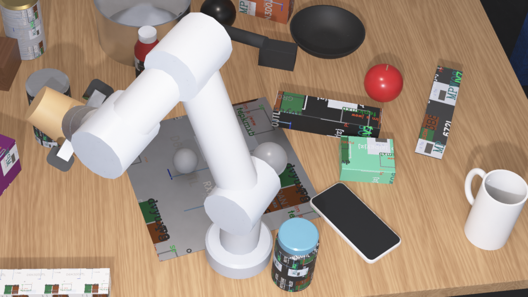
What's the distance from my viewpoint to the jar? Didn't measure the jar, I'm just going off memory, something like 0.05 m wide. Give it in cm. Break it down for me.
Actual span ≈ 5.9 cm
Edge pixels: (274, 250), (316, 259)
Apparent span = √((316 - 274)² + (259 - 250)²) = 43 px
Focal length ≈ 880 px
Distance = focal length × actual span / apparent span = 880 × 5.9 / 43 = 120.7 cm
